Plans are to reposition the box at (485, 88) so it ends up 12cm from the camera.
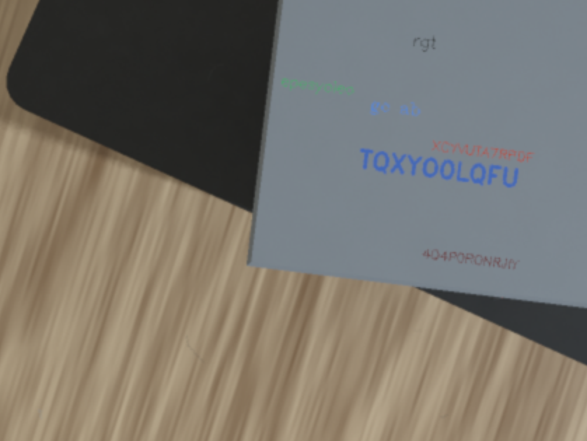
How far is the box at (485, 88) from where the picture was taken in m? Approximately 0.141 m
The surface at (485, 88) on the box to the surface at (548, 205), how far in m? Approximately 0.022 m
